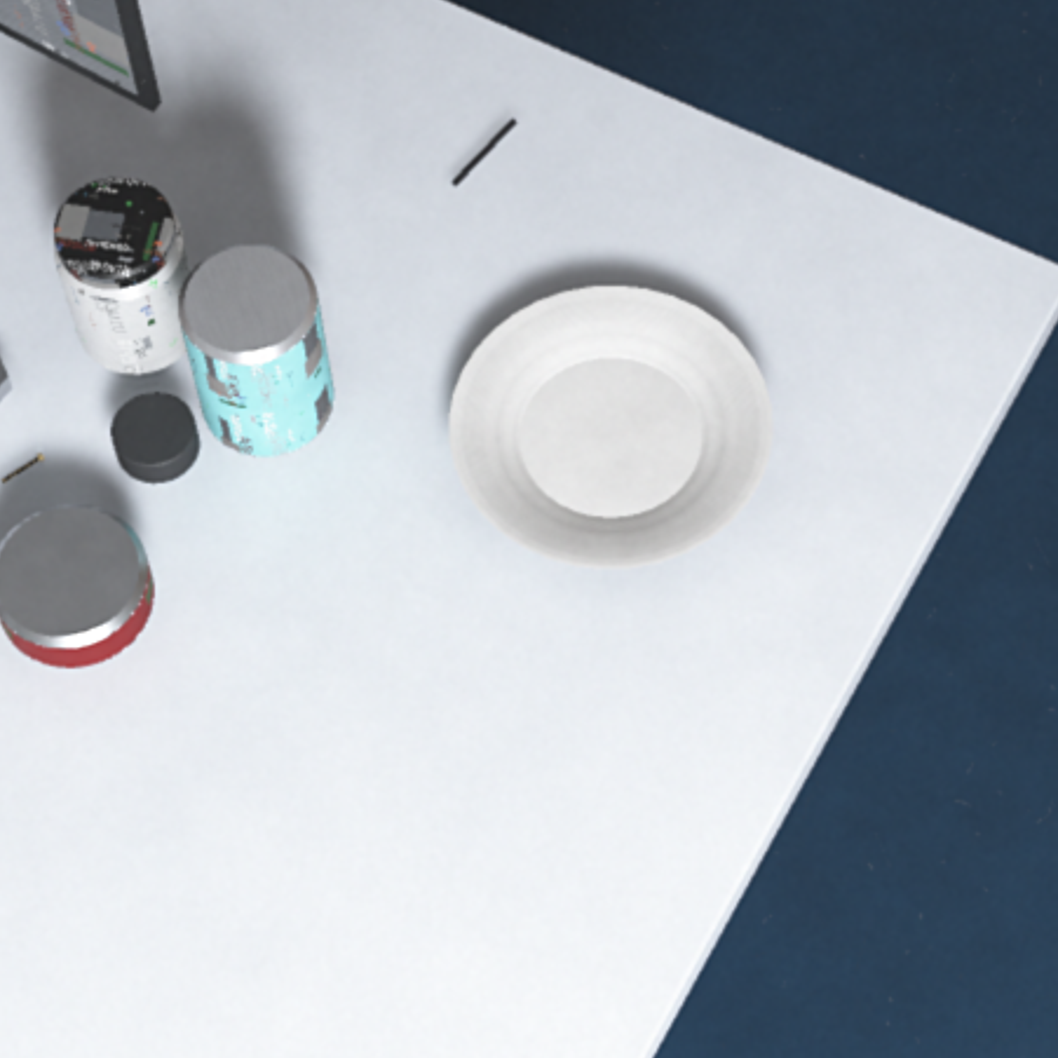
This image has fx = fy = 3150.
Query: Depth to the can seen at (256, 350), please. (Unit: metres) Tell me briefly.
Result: About 1.64m.
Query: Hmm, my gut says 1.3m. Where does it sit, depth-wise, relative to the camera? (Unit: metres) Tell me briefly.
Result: 1.64m from the camera.
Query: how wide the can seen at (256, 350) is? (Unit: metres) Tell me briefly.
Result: That'd be about 0.07m.
